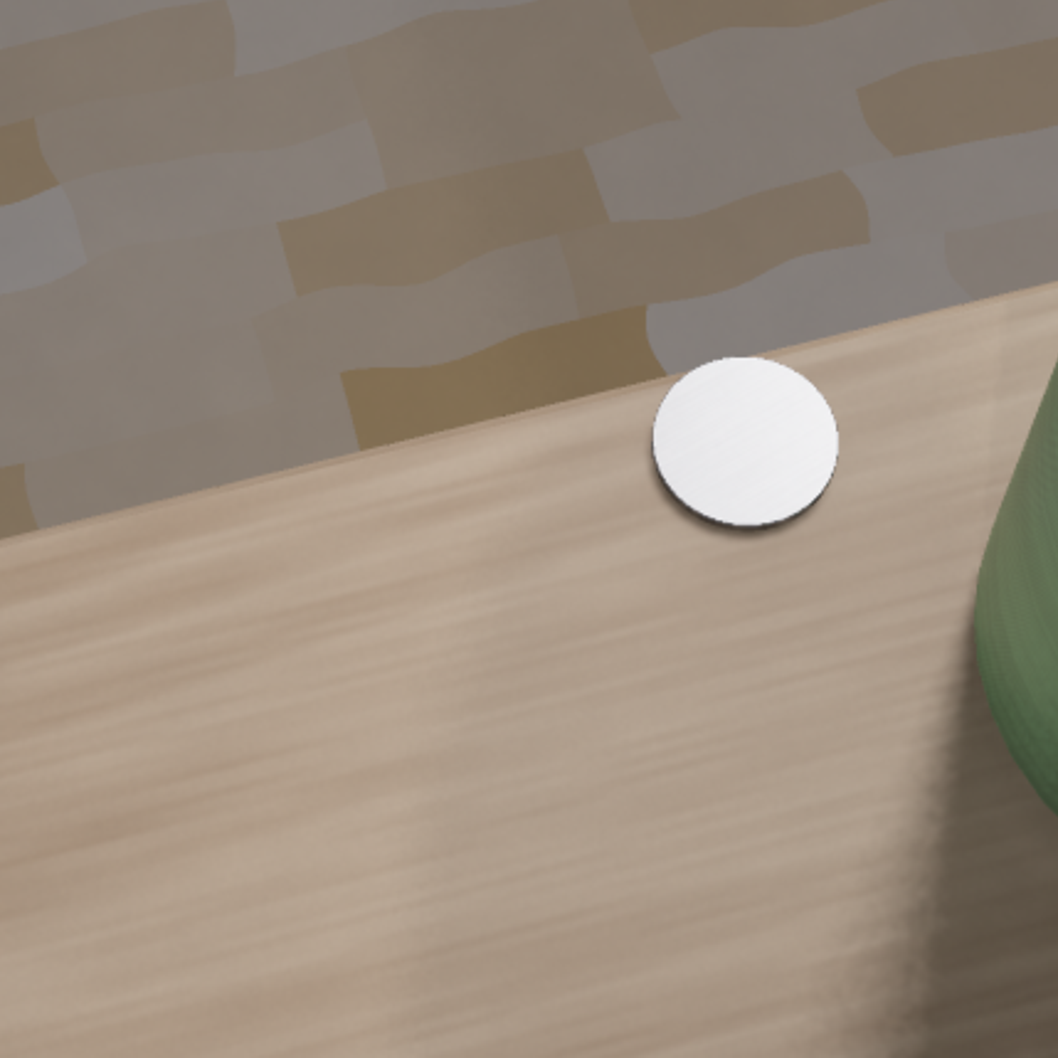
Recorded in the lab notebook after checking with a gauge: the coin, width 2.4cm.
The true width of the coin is 2.4cm.
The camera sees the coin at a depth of 35.6cm.
